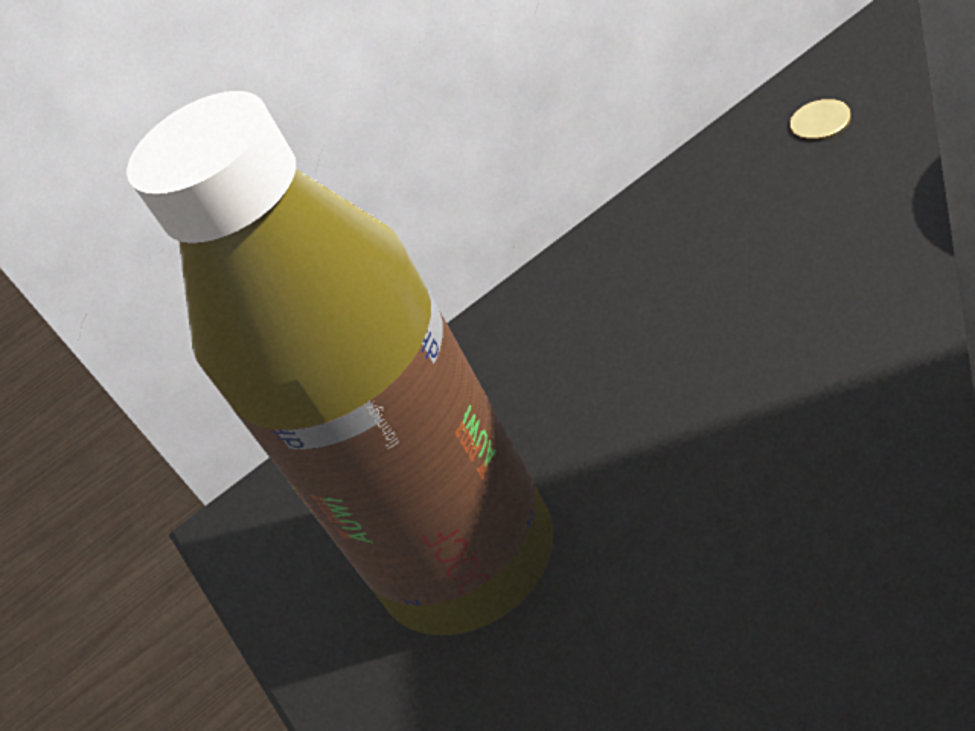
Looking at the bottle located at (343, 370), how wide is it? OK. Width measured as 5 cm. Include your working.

Physical span = 5.0 cm (given)
So the width is 5.0 cm.
